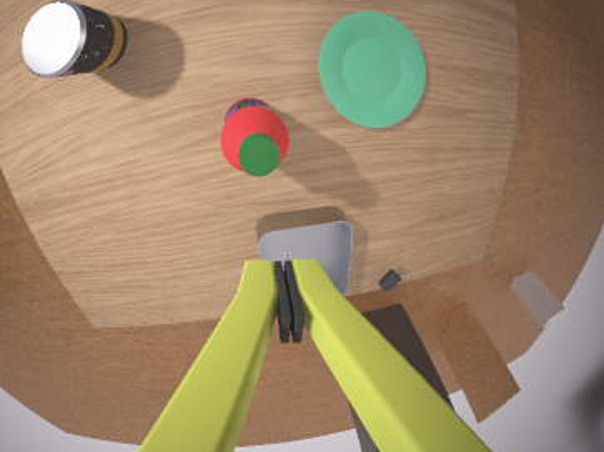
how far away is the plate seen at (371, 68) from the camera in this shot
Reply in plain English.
The camera sees the plate seen at (371, 68) at a depth of 30.3 cm.
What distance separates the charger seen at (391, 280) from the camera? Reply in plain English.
Measured from the camera, the charger seen at (391, 280) is 47.8 cm away.
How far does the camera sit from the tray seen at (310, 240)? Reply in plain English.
Along the camera's viewing axis, the tray seen at (310, 240) is 41.9 cm out.
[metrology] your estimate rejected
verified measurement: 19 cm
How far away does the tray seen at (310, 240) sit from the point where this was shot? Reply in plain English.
The scene depth at the tray seen at (310, 240) is 19 cm.
